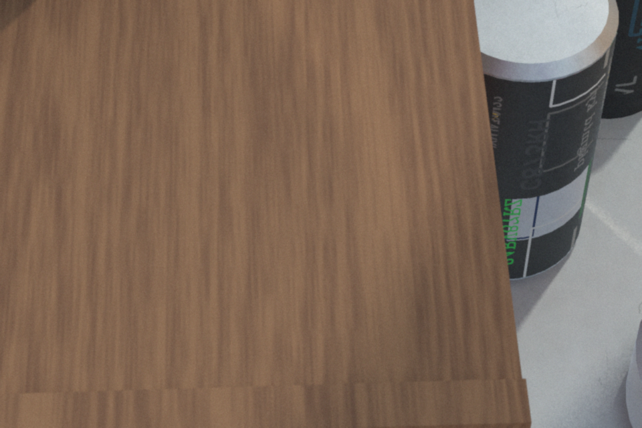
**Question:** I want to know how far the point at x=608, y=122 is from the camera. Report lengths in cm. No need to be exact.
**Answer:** Looks like 78 cm.

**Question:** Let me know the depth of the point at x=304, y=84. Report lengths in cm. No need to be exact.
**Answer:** 34 cm from the camera.

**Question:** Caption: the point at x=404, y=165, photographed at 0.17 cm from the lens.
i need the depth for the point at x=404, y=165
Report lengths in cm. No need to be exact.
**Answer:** I think there's been a mix-up: it looks like 33 cm, not 0.17 cm.

